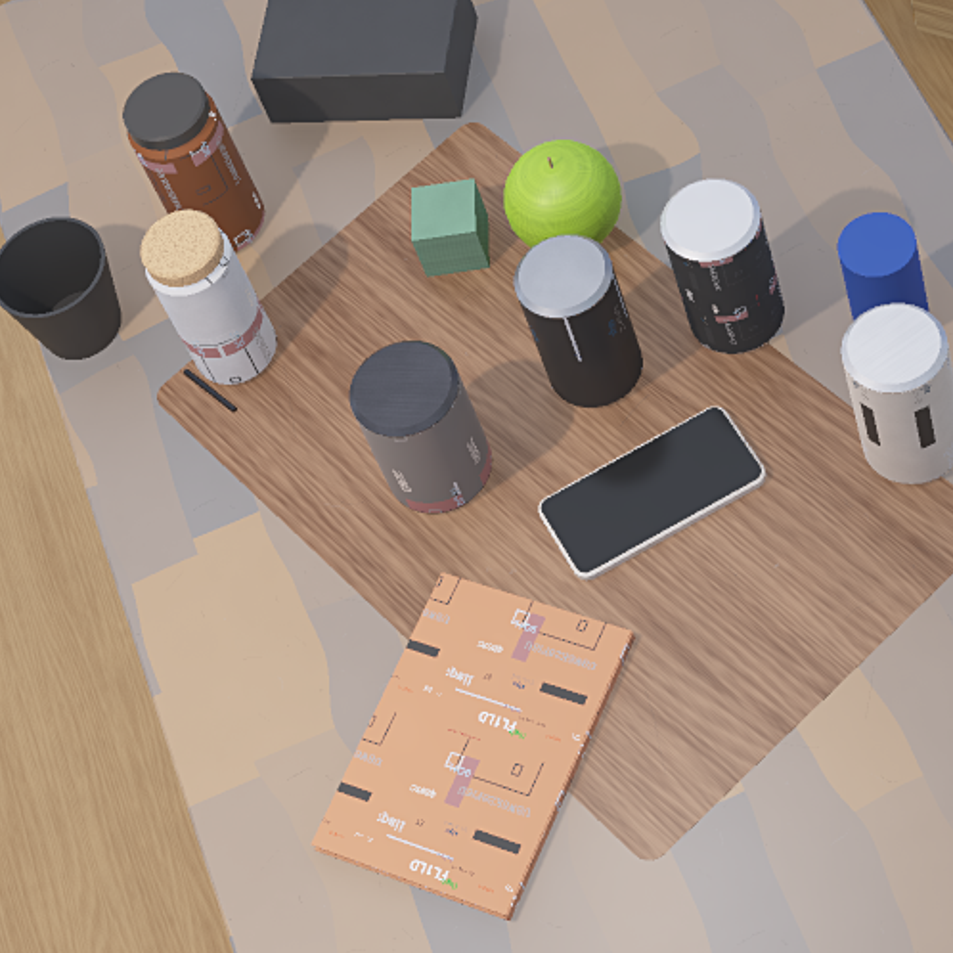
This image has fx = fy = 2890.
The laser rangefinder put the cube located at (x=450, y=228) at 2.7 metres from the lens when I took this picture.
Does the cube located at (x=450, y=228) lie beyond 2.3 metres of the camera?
Yes.
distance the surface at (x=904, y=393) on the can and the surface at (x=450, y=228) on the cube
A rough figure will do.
Around 0.5 metres.
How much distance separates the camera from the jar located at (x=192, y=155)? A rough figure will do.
Around 2.7 metres.
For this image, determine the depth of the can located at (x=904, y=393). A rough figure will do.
Around 2.4 metres.
